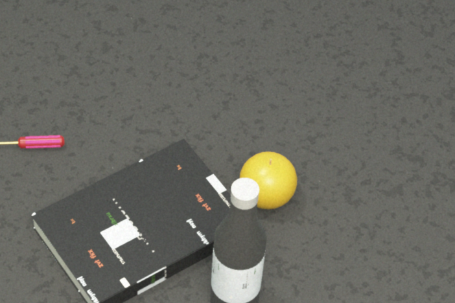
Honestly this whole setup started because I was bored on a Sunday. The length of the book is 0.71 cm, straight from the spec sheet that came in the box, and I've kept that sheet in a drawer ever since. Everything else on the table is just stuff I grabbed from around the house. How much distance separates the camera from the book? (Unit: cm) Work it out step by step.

0.71 cm can't be right, so I'll go by the picture.
Physical size ≈ 23.2 cm
Edge pixels: (61, 267), (219, 181)
Apparent size = sqrt((219 - 61)^2 + (267 - 181)^2) = 180 px
Focal length ≈ 1190 px
Depth = focal length * physical size / apparent size = 1190 * 23.2 / 180 = 153.4 cm
